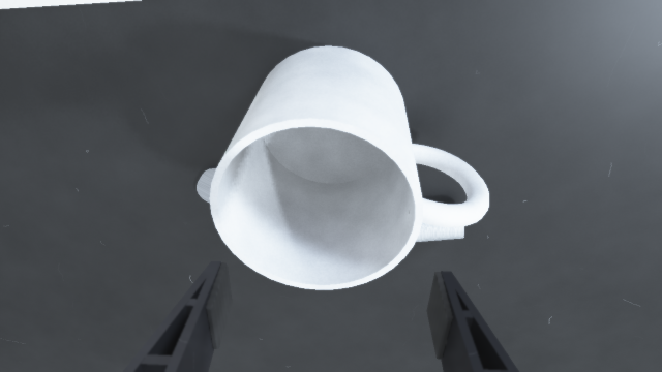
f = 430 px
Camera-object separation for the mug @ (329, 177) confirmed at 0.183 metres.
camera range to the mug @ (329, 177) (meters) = 0.183
